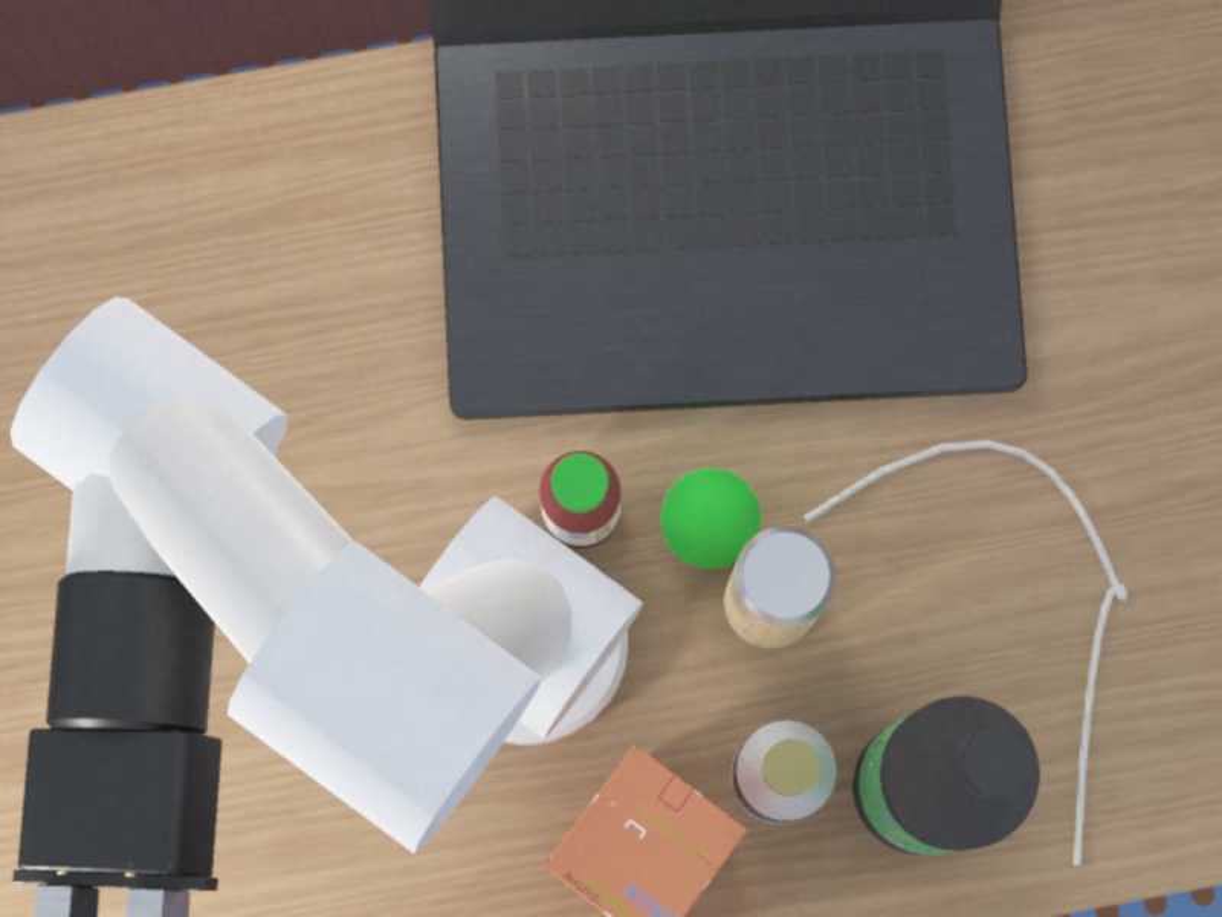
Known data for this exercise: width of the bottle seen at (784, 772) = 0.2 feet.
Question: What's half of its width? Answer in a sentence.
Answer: That comes to 0.1 feet.

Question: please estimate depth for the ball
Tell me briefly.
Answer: 5.4 feet.

